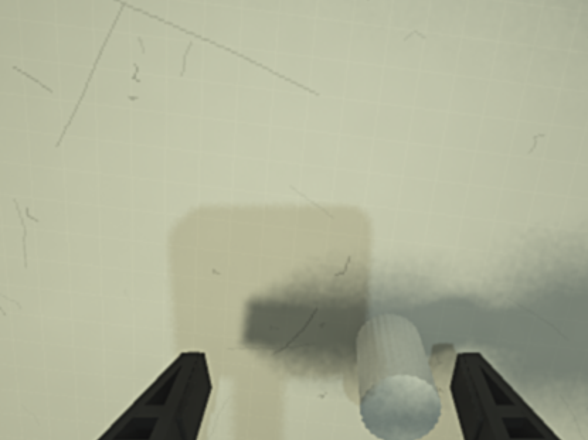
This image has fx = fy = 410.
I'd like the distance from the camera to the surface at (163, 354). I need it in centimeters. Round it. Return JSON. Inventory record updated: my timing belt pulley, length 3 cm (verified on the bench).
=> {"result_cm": 14}
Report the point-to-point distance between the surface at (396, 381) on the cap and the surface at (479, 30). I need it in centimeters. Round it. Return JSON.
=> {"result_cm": 9}
